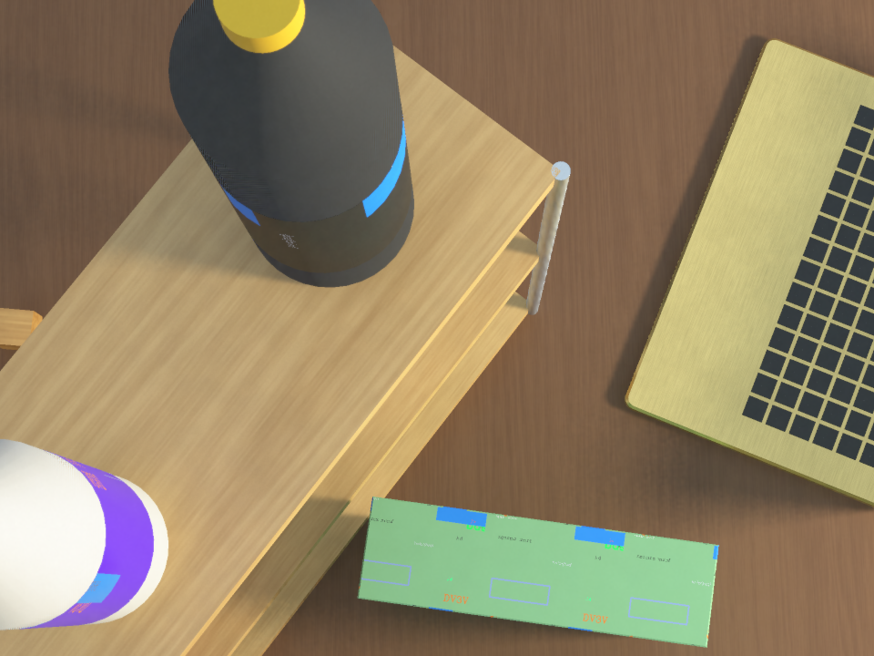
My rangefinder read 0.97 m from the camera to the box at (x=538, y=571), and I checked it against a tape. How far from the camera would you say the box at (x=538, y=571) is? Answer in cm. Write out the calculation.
Distance from the camera ≈ 97.0 cm (given)
Answer: 97.0 cm
